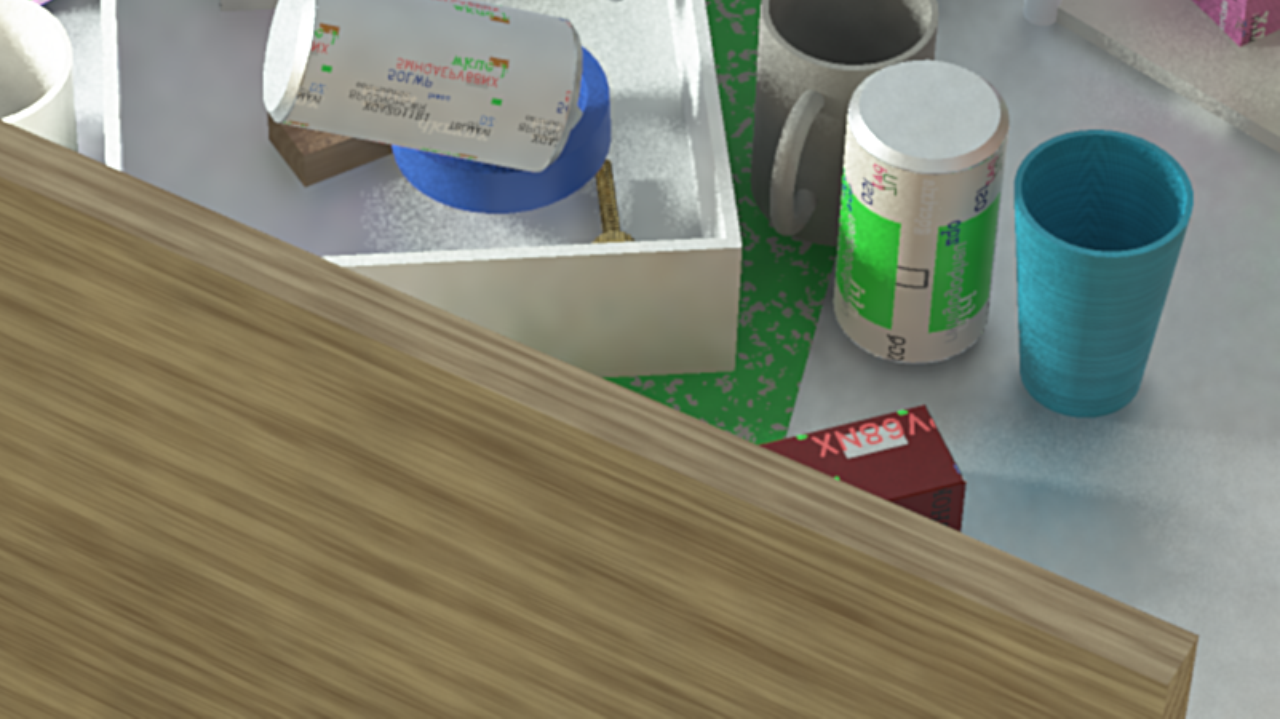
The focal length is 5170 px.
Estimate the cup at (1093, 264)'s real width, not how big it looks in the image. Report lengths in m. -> 0.06m.
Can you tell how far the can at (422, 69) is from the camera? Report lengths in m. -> 2.13m.
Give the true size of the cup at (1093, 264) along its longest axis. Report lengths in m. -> 0.12m.
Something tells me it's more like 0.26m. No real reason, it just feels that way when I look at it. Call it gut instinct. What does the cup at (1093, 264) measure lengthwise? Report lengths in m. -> 0.12m.
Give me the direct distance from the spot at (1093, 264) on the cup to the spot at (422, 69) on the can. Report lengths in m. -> 0.29m.
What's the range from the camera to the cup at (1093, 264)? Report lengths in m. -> 2.08m.
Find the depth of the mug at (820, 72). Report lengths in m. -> 2.16m.
